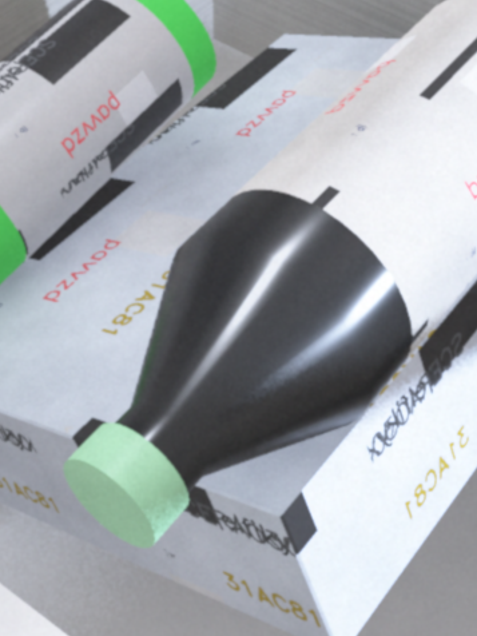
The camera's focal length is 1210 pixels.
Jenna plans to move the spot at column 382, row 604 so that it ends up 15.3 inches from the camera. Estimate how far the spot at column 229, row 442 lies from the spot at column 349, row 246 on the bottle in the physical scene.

Straight line: 2.3 inches.

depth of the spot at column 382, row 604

Depth: 18.3 inches.

